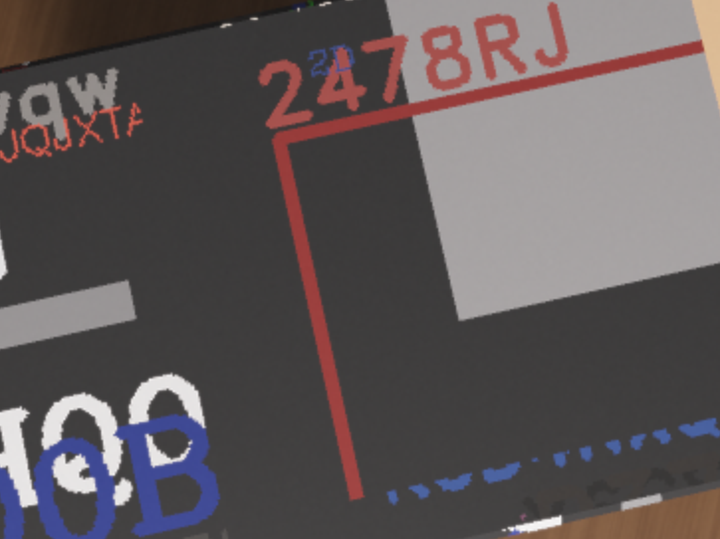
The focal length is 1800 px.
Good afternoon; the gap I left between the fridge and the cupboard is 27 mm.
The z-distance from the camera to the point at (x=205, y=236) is 186 mm.
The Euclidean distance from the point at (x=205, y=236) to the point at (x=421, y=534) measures 38 mm.
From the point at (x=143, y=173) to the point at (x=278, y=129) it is 15 mm.
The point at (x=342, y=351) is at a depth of 185 mm.
